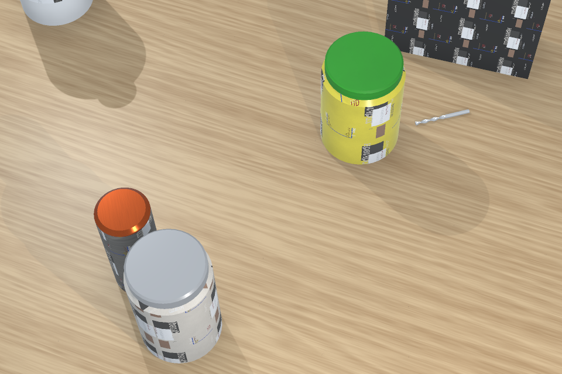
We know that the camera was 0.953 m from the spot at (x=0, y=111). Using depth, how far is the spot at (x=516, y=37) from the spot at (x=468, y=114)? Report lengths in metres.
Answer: roughly 0.08 m
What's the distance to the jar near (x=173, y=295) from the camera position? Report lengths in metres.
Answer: roughly 0.73 m
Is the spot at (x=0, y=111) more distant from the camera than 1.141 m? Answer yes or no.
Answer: no
